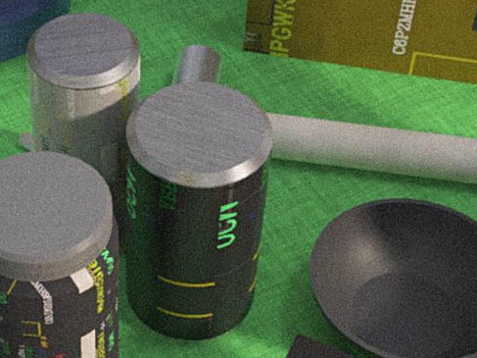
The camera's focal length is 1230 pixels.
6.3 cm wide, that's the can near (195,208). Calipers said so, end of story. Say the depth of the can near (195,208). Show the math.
True span = 6.3 cm, as given
Endpoints: (127, 210), (264, 211)
Span in pixels = √((264 − 127)² + (211 − 210)²) = 137 px
Distance = focal length × true span ÷ span in pixels = 1230 × 6.3 ÷ 137 = 56.6 cm
